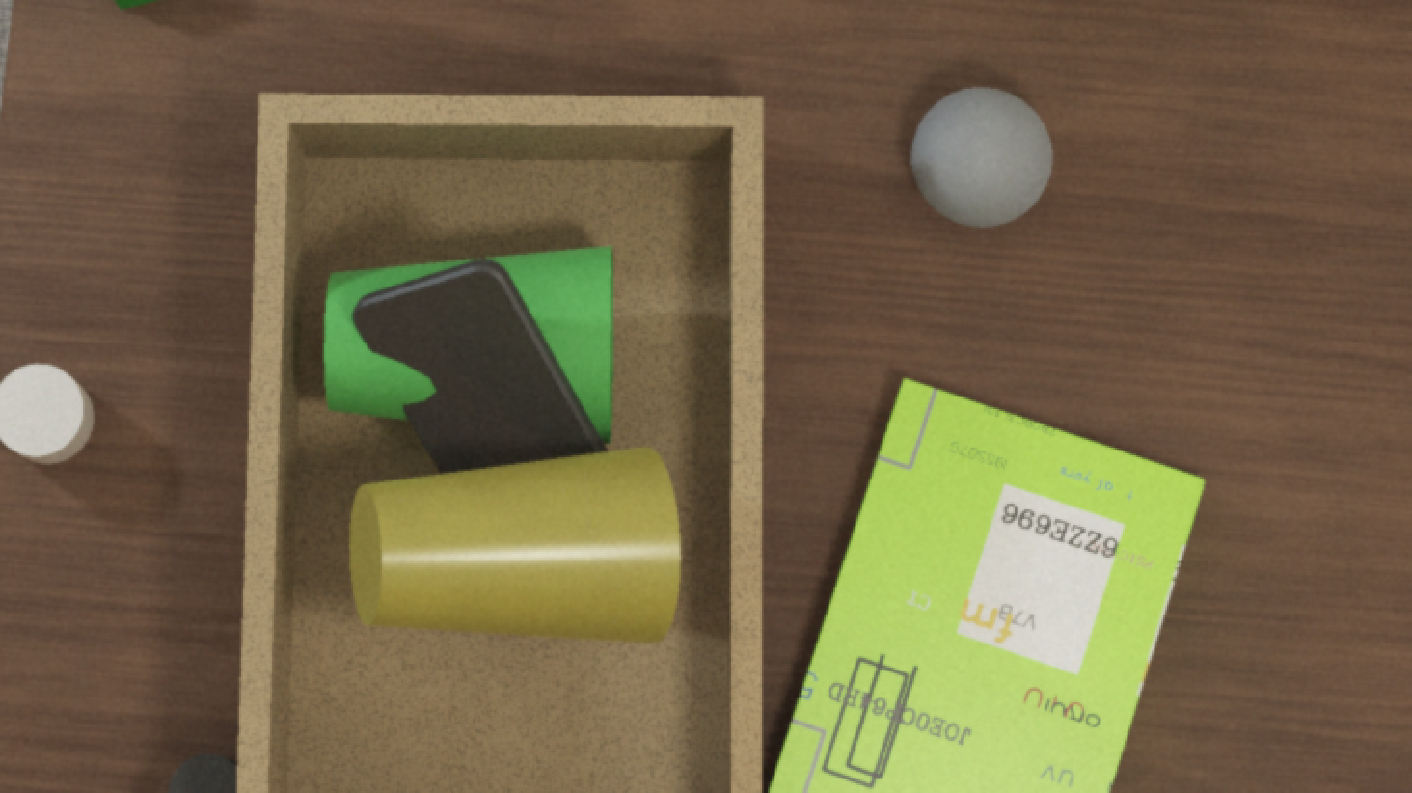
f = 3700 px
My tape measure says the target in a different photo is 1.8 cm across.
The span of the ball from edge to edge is 5 cm.
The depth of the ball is 147 cm.
